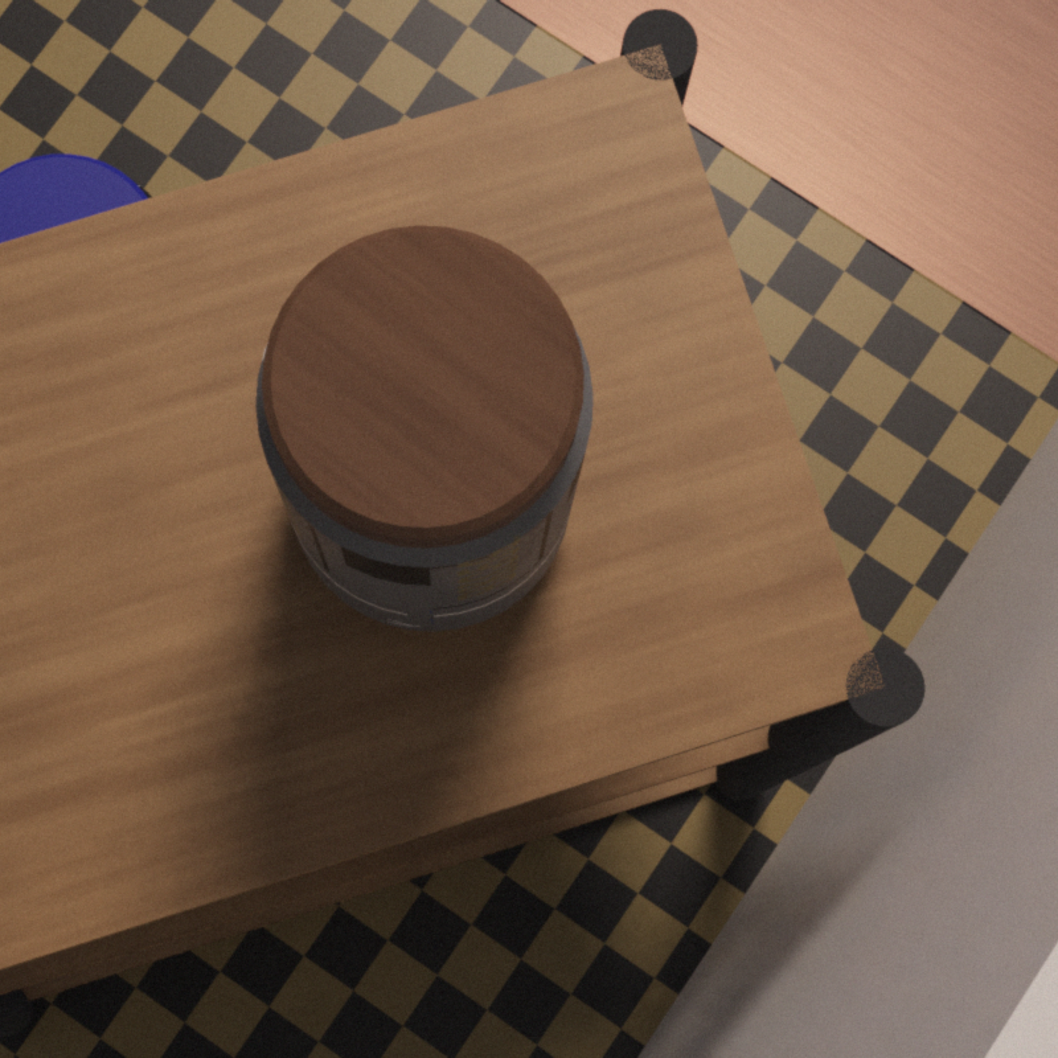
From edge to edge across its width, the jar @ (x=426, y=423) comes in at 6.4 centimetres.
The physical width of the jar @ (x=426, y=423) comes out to 6.4 centimetres.
